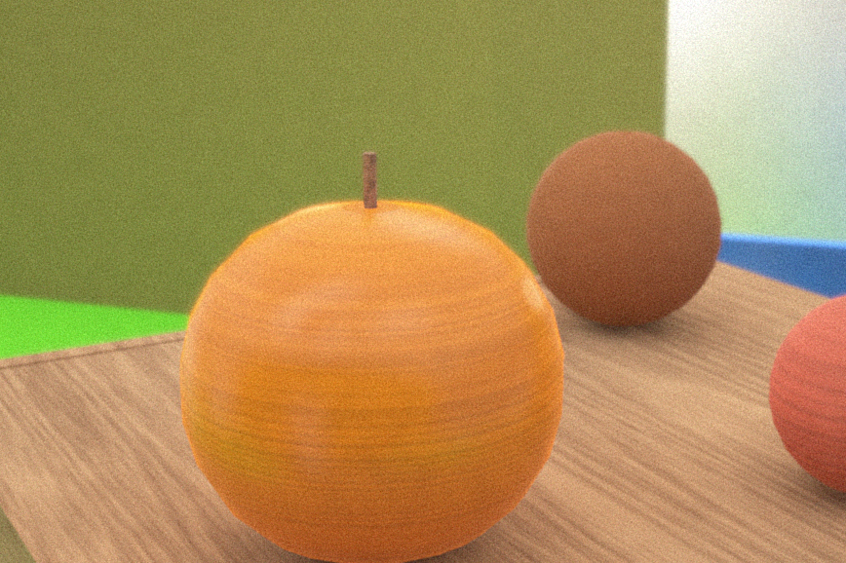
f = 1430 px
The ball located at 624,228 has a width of 2.2 inches.
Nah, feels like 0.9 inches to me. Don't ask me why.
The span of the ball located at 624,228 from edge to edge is 2.2 inches.
